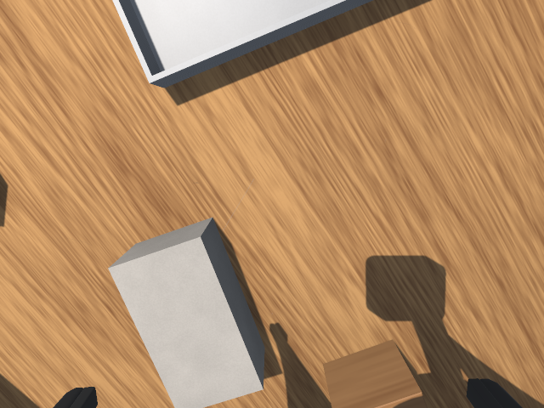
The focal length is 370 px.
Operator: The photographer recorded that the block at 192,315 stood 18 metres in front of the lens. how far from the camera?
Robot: 18 metres can't be right. It looks like about 0.178 metres.
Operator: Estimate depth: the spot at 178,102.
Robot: 0.191 metres
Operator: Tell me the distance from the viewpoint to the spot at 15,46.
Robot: 0.185 metres
